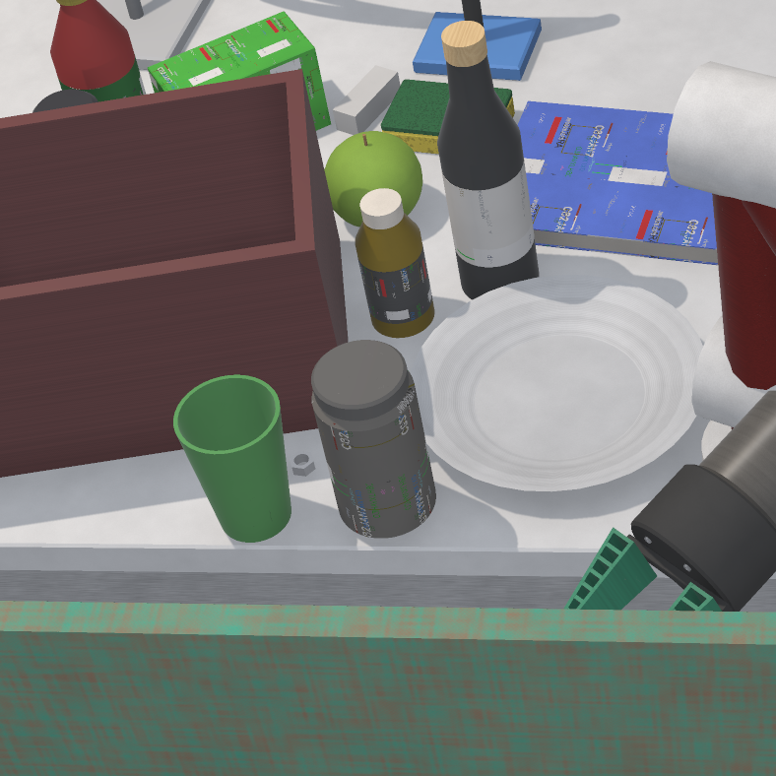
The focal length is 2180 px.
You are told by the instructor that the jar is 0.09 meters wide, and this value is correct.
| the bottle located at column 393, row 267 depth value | 2.1 meters |
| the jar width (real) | 0.09 meters |
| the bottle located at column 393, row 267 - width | 0.06 meters |
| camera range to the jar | 1.89 meters |
